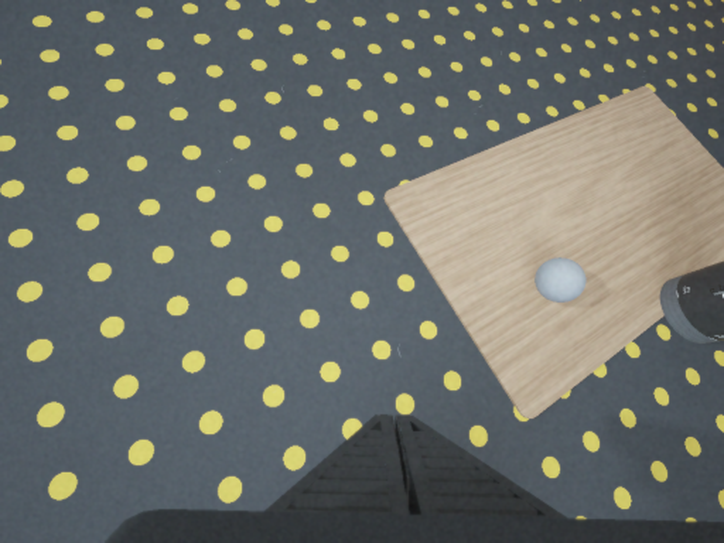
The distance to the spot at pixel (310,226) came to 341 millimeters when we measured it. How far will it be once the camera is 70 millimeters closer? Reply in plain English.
Going by the figure you gave, it's 271 millimeters.

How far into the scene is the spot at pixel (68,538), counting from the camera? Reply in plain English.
231 millimeters.

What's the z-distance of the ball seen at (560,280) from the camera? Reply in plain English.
Depth: 324 millimeters.

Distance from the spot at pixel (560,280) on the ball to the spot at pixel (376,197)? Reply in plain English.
I get 189 millimeters.

